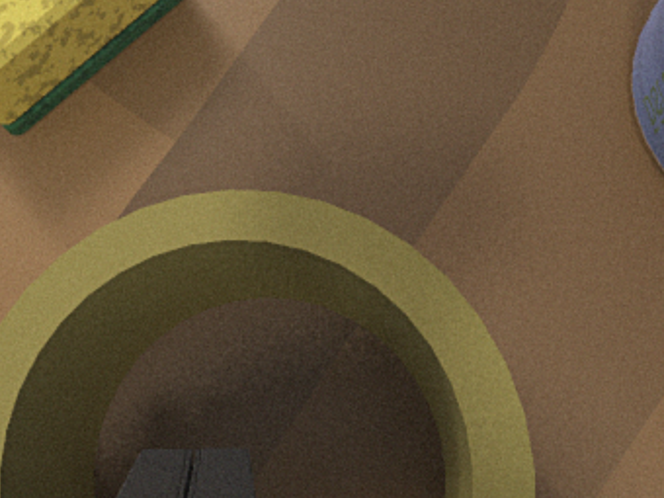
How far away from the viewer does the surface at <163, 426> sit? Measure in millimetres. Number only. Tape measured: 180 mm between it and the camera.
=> 180
